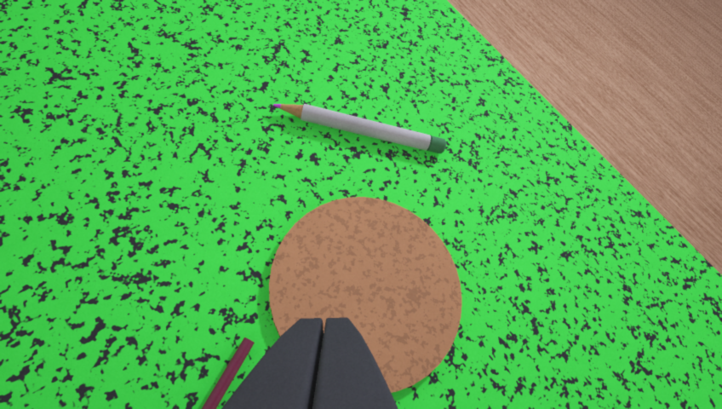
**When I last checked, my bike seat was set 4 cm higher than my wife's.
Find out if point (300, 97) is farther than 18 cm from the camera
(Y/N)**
Y

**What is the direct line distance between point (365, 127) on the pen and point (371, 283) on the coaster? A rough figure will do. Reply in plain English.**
Going straight from point (365, 127) on the pen to point (371, 283) on the coaster covers 9 cm.

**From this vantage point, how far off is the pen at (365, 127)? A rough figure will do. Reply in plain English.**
In camera coordinates, the pen at (365, 127) has a depth of 22 cm.

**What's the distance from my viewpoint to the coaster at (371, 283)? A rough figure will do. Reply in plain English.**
Relative to the camera, the coaster at (371, 283) sits at a depth of 18 cm.

